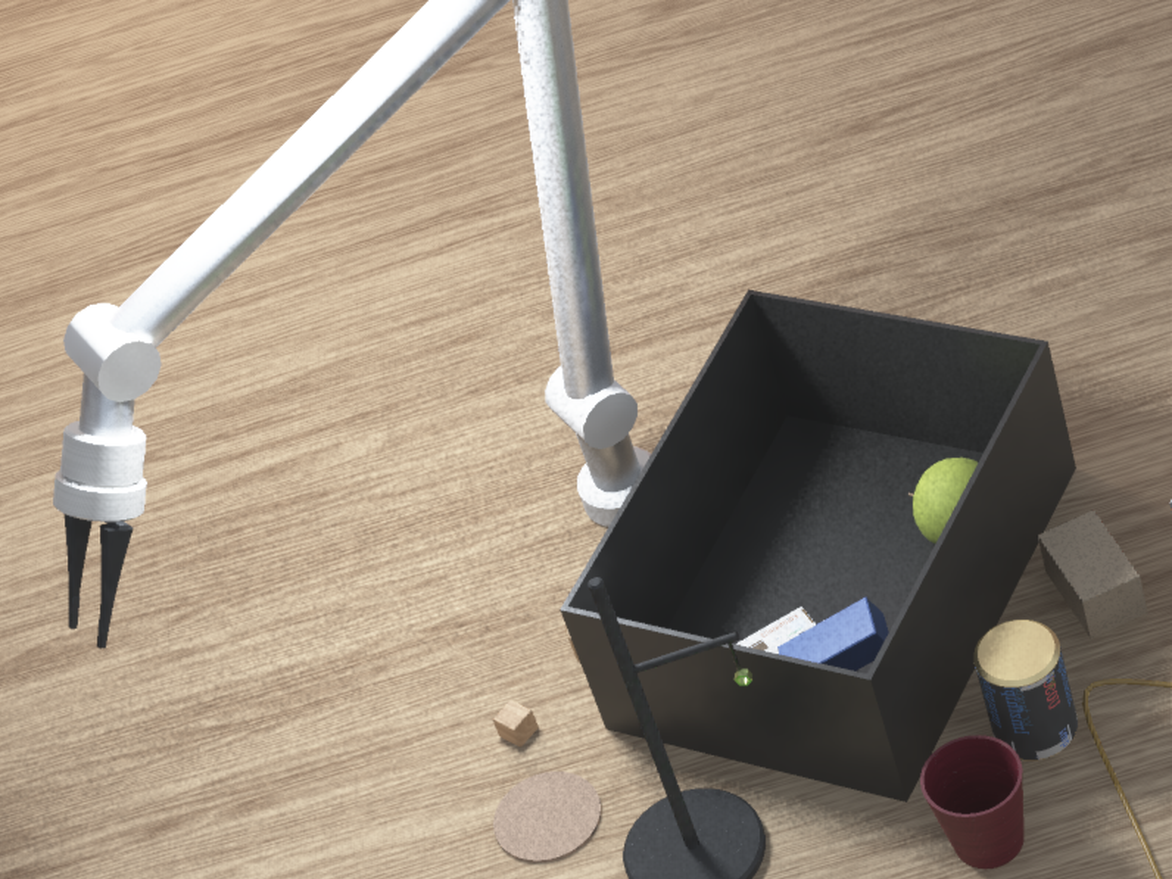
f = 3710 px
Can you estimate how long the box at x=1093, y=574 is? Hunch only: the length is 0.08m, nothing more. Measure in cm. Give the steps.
Depth ≈ 329.3 cm
Opposite edges: (1060, 525), (1125, 622)
Size in pixels = √((1125 − 1060)² + (622 − 525)²) = 117 px
True size = depth × size in pixels ÷ focal length = 329.3 × 117 ÷ 3710 = 10.4 cm
